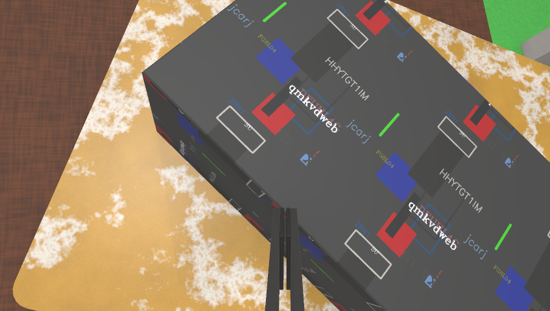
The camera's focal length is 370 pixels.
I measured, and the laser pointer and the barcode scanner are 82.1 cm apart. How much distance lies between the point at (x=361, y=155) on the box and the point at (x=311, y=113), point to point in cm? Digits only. 3.3
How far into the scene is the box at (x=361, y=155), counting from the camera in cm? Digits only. 18.6
